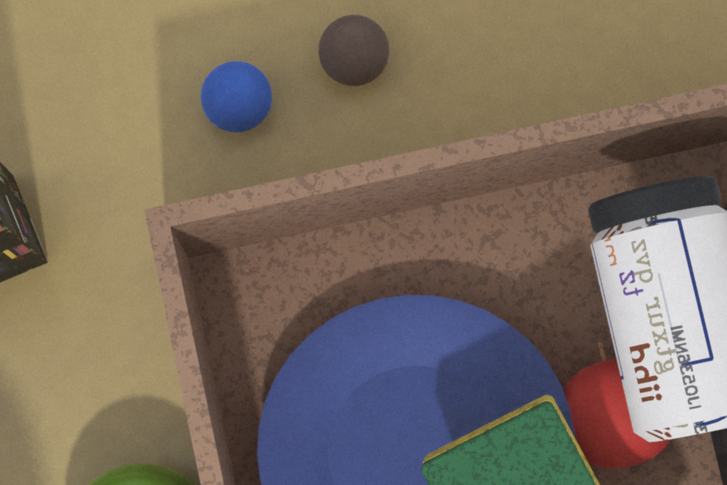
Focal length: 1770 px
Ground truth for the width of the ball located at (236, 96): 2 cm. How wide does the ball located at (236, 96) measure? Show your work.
Actual size ~ 2.0 cm (from the question)
So the width is 2.0 cm.
